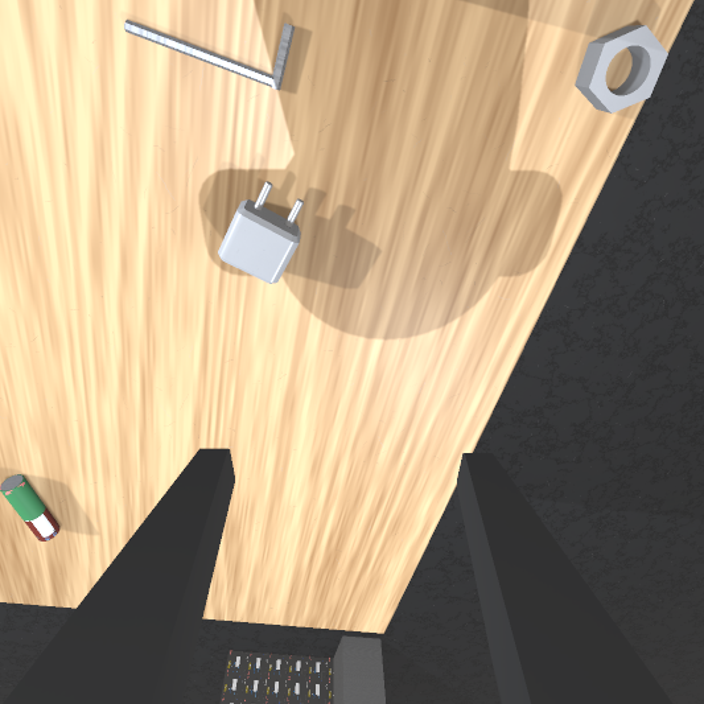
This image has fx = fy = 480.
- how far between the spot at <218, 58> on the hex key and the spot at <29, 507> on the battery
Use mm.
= 371
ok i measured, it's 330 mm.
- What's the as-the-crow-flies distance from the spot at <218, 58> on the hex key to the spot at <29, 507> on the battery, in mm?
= 330
